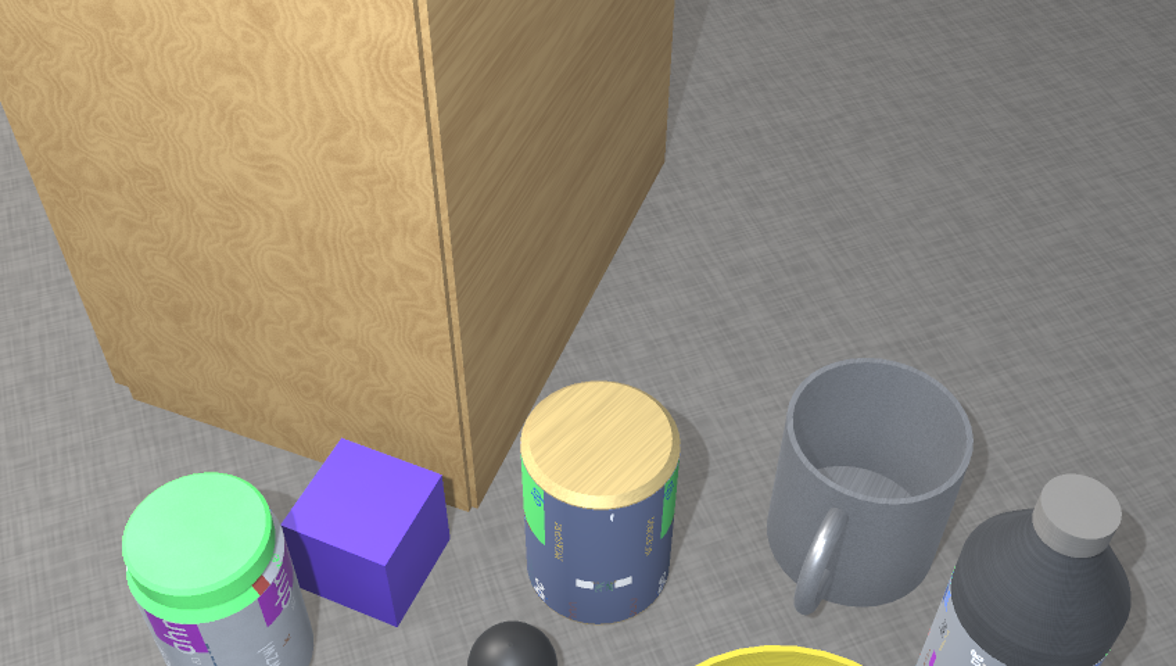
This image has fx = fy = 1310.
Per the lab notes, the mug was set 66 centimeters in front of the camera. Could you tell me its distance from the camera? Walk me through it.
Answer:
Depth = 66.0 cm (from the question)
There's nothing to calculate: the depth is 66.0 cm.
